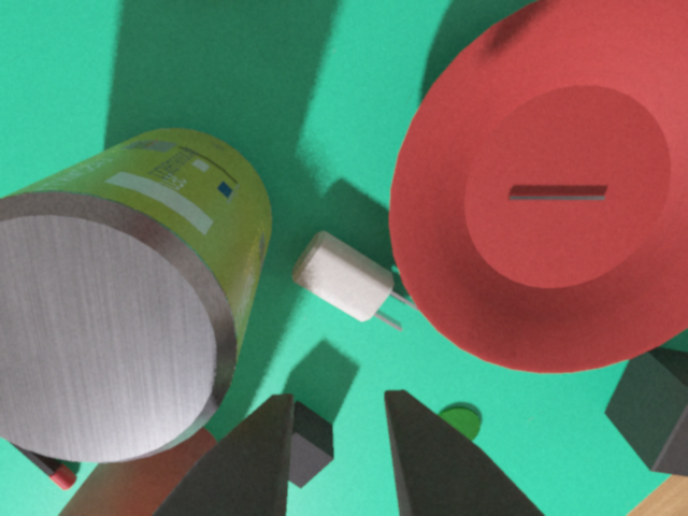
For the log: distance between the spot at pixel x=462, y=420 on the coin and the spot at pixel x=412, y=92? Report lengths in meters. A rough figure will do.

0.17 metres.

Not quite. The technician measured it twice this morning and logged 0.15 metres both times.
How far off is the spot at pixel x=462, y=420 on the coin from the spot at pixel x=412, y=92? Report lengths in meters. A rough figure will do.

0.15 metres.

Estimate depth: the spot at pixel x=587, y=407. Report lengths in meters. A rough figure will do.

0.25 metres.

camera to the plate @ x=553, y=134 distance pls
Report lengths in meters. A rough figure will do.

0.19 metres.

